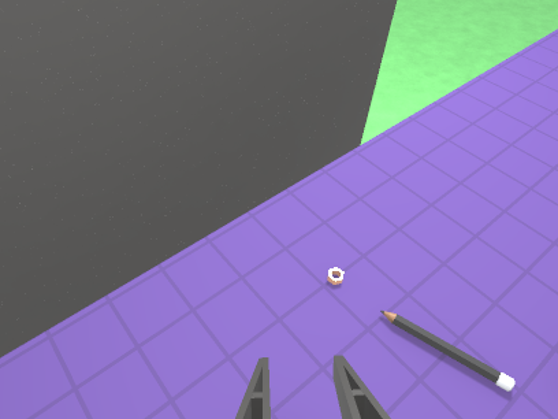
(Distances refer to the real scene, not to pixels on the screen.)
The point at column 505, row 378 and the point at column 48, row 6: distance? roughly 59.1 cm
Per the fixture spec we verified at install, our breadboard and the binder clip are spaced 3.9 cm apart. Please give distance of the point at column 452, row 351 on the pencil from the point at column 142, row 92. roughly 54.4 cm
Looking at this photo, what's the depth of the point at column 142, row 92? roughly 62.2 cm
